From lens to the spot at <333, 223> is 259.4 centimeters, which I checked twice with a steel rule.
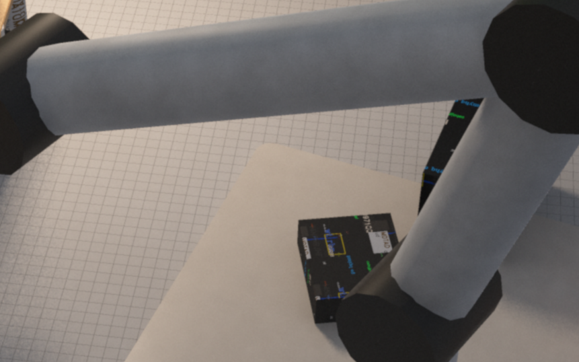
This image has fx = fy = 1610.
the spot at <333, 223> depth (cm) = 259.4
